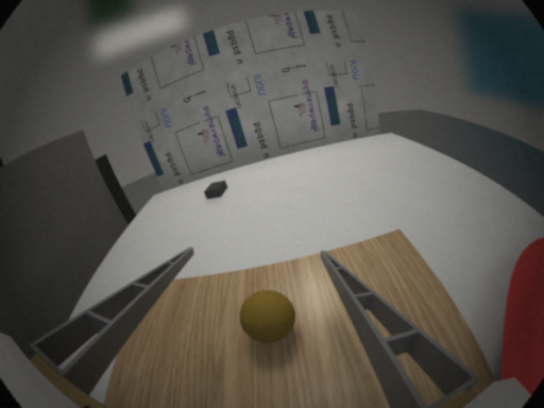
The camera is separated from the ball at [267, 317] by 11 cm.
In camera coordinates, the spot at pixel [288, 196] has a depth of 31.7 cm.
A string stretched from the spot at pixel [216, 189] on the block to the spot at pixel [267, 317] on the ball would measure 29.7 cm.
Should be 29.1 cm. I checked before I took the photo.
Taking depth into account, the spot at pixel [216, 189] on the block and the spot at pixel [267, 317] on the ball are 29.1 cm apart.
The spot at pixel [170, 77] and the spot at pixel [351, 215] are 56.5 cm apart.
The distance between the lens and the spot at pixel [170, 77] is 43.1 cm.
